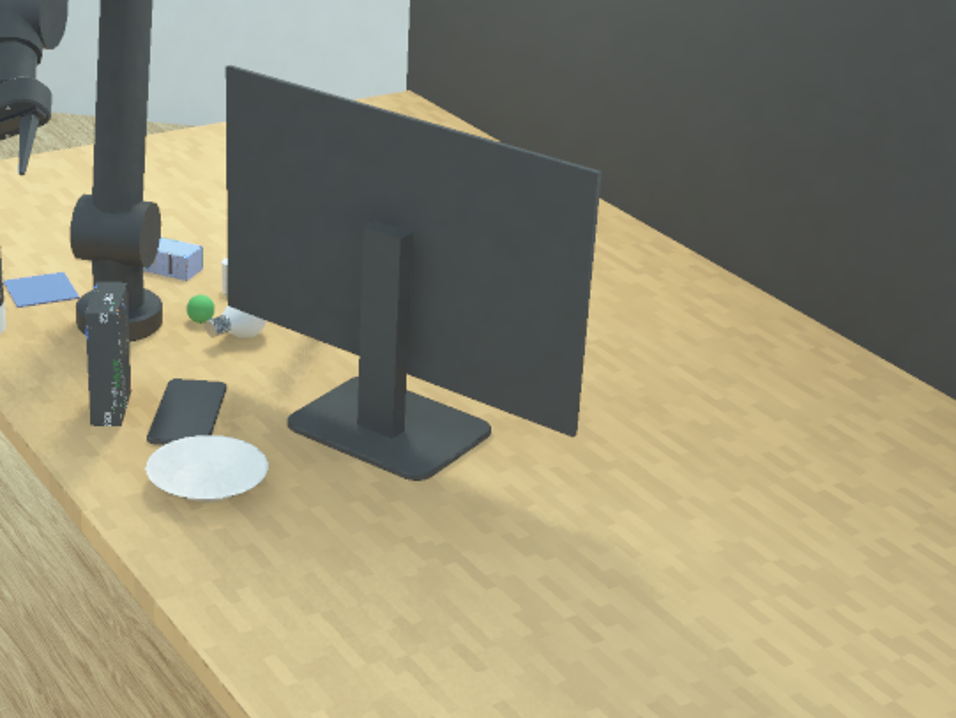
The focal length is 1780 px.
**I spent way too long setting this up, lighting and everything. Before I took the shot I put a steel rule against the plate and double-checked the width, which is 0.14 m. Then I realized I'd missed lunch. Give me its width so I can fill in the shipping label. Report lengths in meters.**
0.14 m

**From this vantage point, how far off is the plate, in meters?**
~2.11 m

